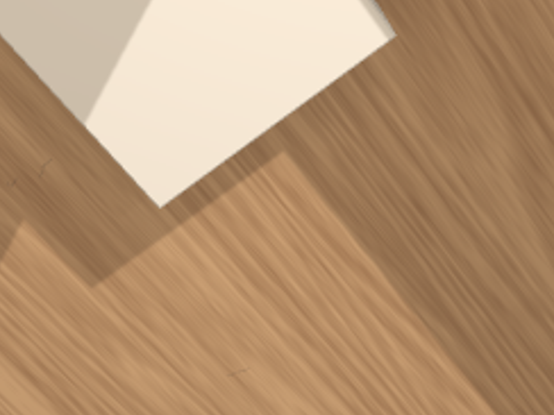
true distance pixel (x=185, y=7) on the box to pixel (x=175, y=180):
0.059 m
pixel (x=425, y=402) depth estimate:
0.419 m
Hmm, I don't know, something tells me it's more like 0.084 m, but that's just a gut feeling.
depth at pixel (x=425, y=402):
0.419 m
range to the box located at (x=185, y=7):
0.298 m
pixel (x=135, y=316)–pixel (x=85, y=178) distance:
0.065 m
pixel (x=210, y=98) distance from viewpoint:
0.311 m
